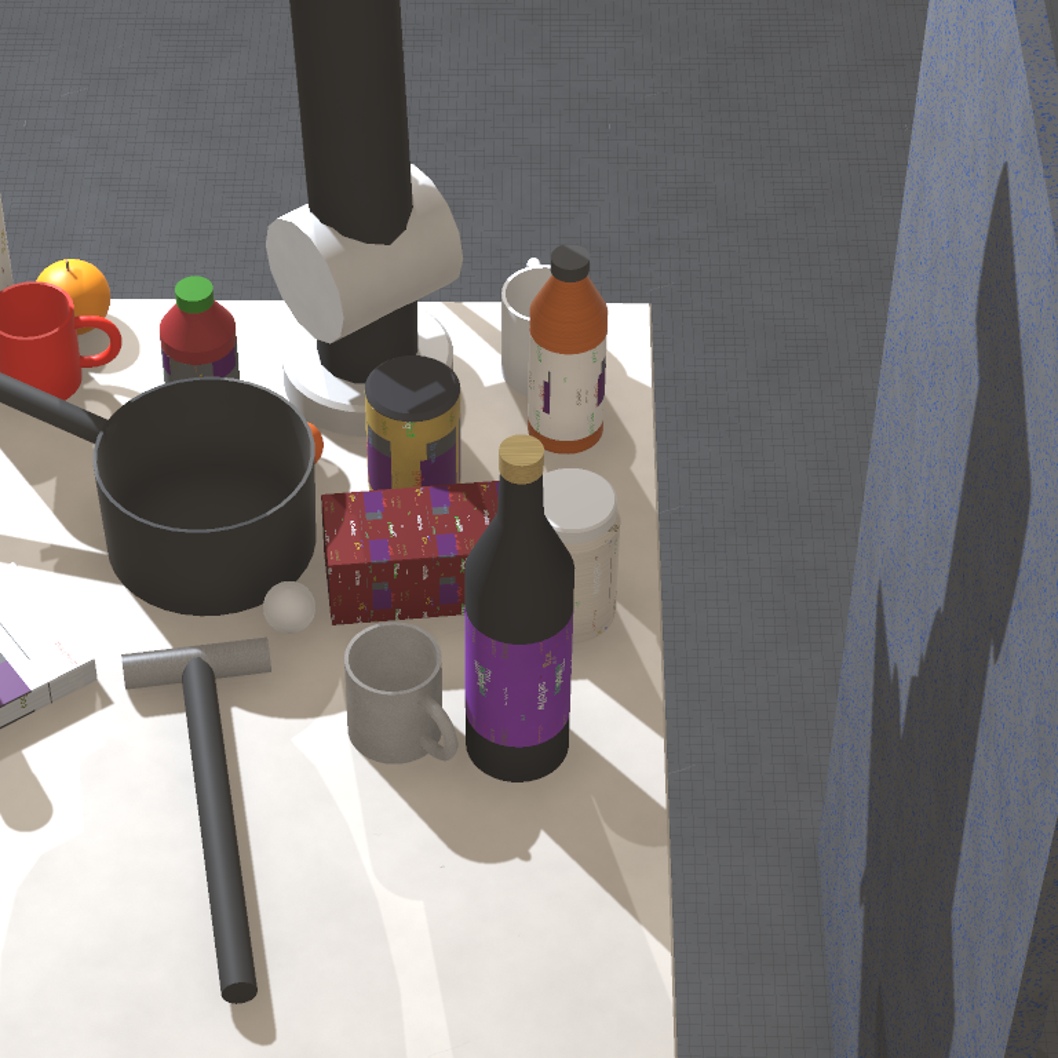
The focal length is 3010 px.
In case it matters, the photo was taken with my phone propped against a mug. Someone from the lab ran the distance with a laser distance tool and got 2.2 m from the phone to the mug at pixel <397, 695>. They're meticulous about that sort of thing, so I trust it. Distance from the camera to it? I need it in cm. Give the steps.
Distance from the camera: about 220.0 cm, as given
Answer: 220.0 cm
